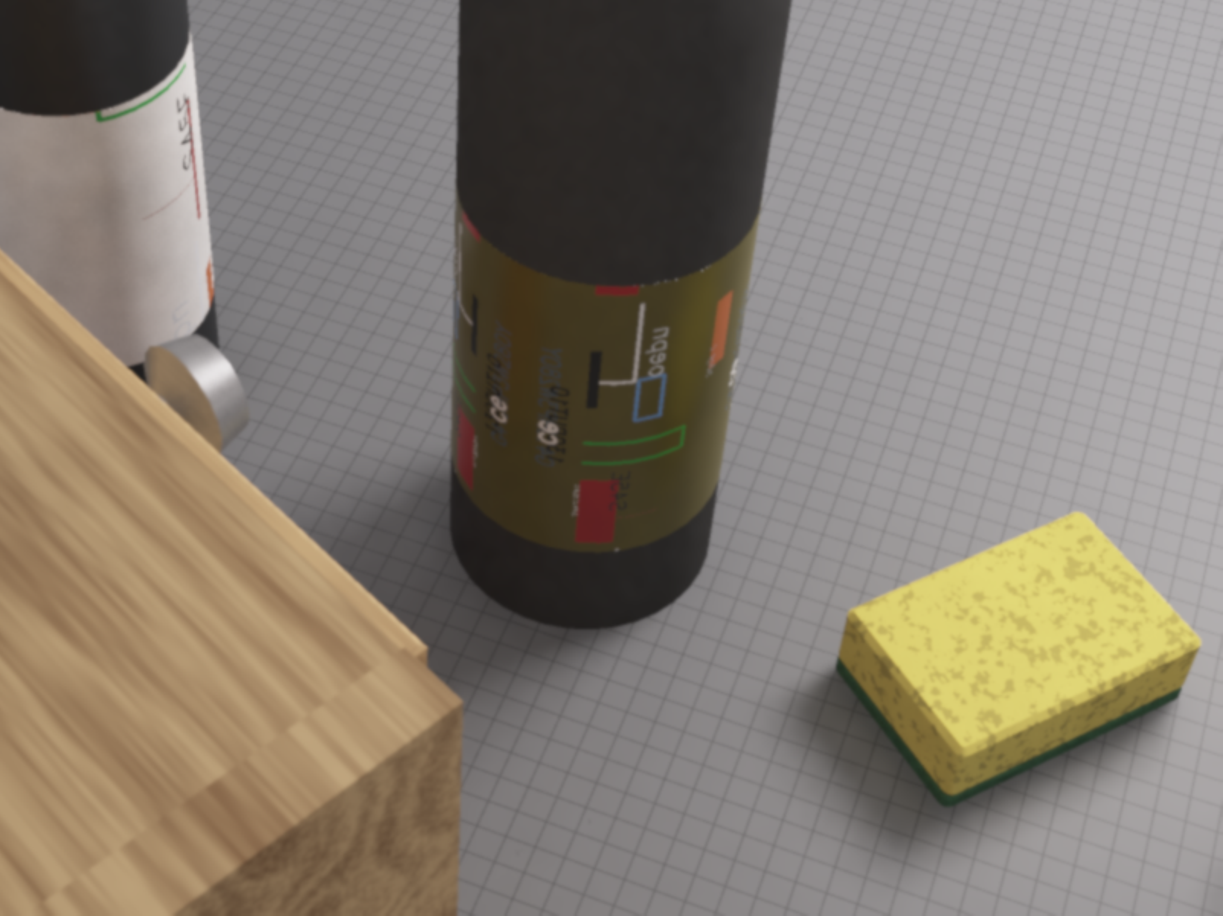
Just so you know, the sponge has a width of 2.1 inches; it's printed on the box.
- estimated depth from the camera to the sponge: 21.2 inches
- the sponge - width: 2.1 inches
